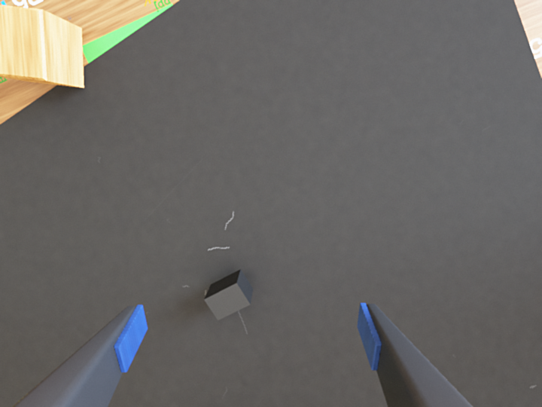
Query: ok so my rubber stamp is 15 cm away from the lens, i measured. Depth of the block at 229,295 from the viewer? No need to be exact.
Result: about 23 cm
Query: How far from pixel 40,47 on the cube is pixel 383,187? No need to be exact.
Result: about 23 cm
